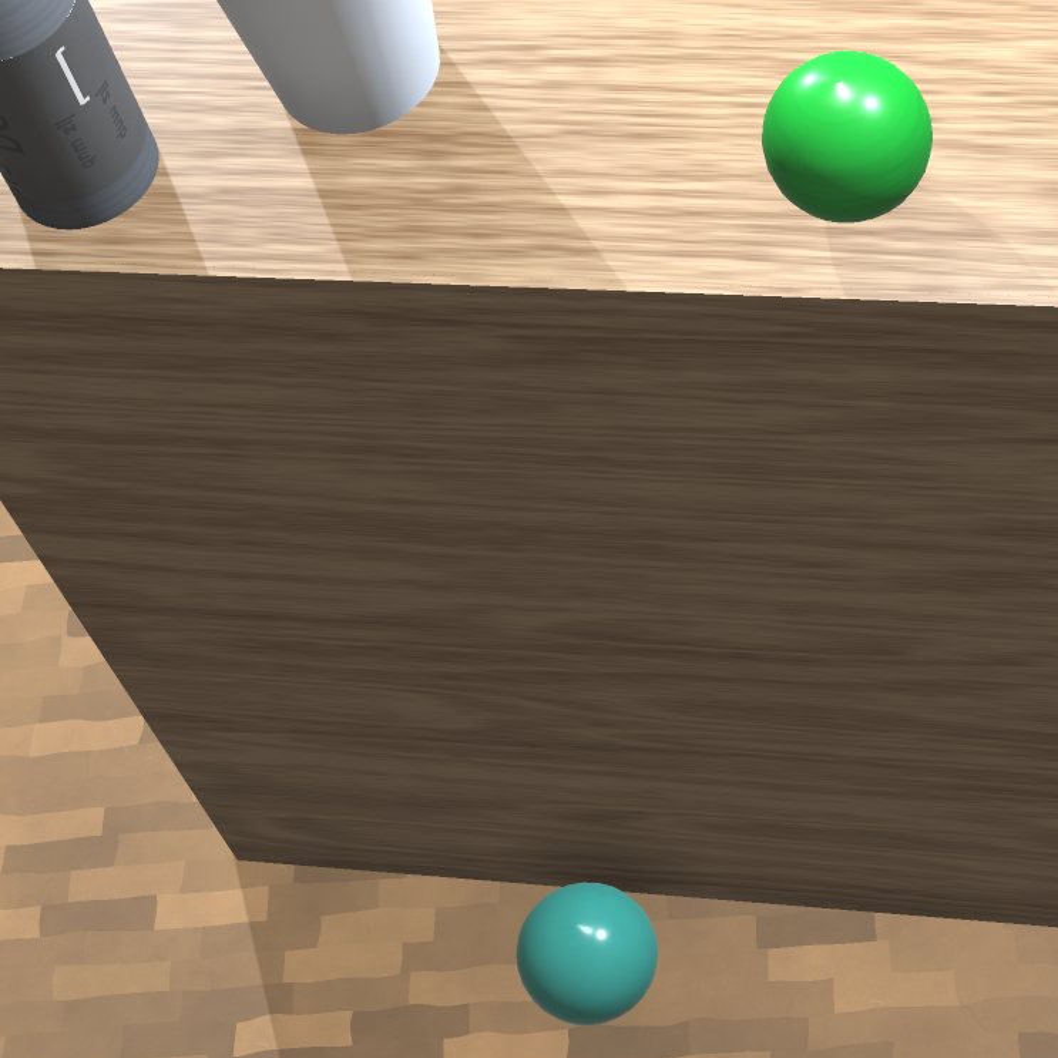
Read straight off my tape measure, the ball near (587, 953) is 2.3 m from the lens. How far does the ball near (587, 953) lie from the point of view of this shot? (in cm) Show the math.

Distance from the camera = 230.0 cm (as stated)
Answer: 230.0 cm
